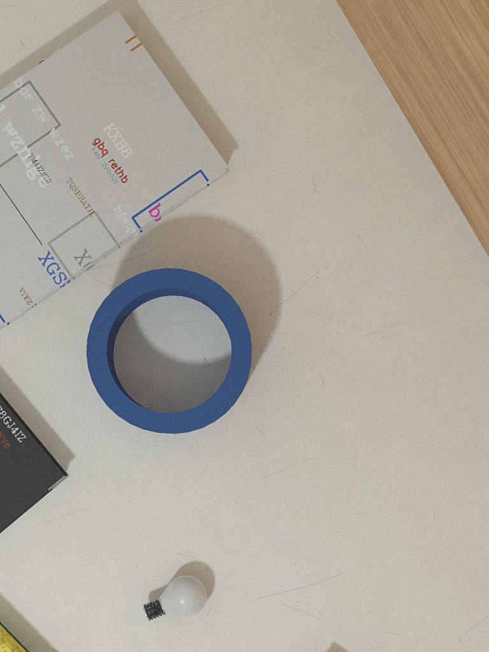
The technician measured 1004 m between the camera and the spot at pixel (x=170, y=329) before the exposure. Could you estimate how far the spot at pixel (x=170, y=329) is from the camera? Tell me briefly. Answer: That 1004 m doesn't fit this picture. I'd estimate 1004 millimetres.
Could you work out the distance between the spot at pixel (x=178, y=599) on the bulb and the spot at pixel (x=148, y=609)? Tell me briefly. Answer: Looks like 22 millimetres.
